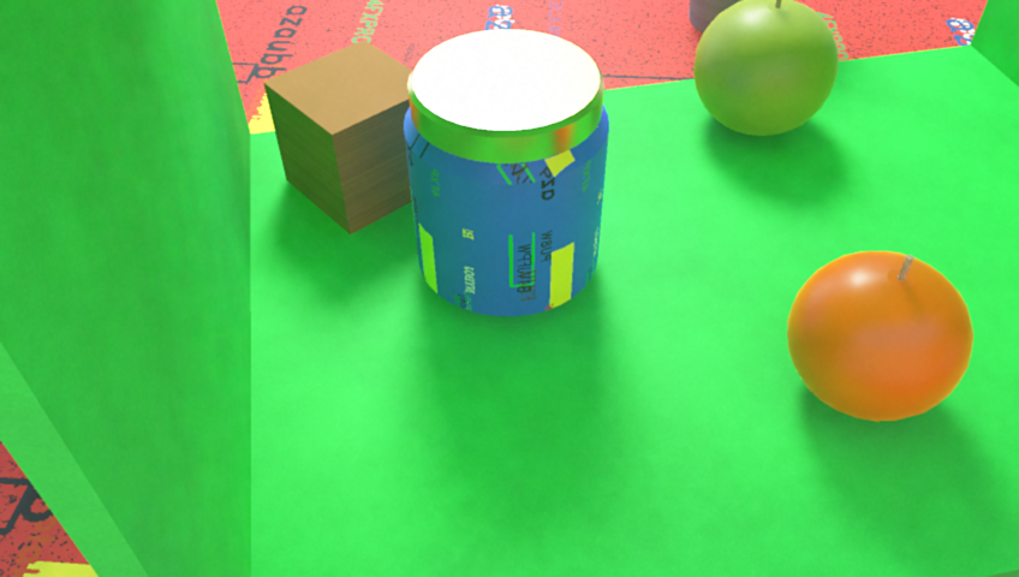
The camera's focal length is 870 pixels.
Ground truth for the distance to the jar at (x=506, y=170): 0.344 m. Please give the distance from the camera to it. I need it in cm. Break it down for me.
Distance ~ 34.4 cm, as given
Answer: 34.4 cm
